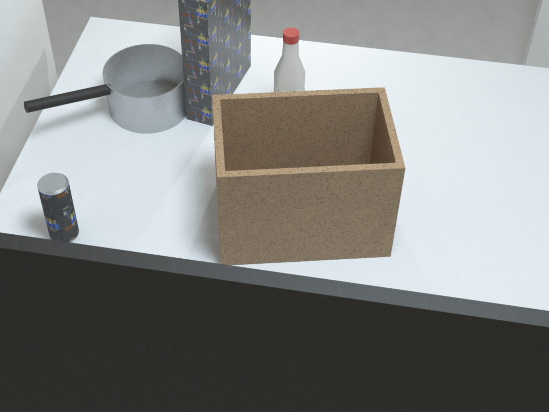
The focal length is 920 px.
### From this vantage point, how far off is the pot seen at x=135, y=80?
194 cm

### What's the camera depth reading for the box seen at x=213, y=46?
174 cm

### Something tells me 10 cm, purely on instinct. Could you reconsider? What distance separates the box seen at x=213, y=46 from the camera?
174 cm

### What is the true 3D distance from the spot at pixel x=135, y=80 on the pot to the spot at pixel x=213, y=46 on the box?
27 cm

